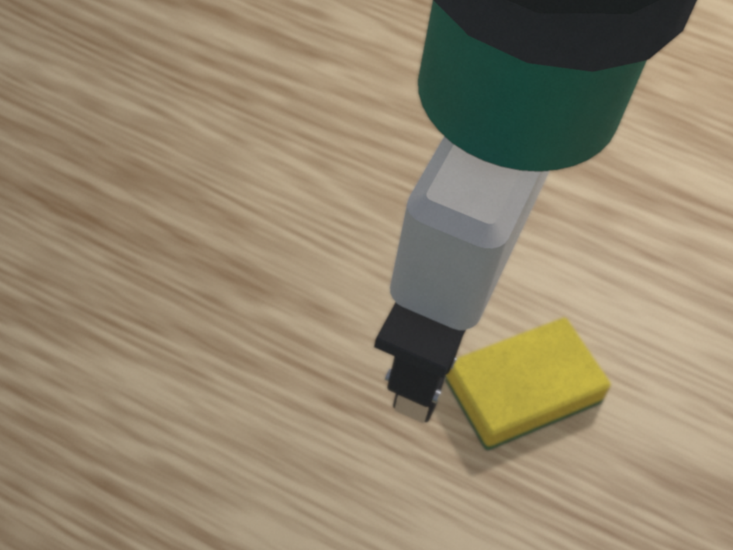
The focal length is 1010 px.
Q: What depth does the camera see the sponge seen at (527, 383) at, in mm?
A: 652 millimeters.
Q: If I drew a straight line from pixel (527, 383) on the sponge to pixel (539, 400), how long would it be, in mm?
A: 14 millimeters.
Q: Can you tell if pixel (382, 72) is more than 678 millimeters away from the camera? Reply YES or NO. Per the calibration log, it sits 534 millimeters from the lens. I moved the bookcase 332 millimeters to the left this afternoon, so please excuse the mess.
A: NO.
